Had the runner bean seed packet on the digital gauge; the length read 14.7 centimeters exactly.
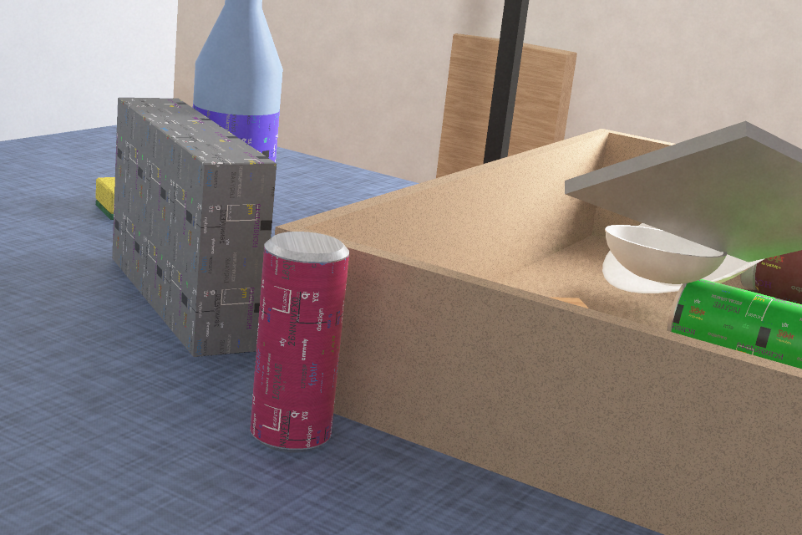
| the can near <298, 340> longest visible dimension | 14 centimeters |
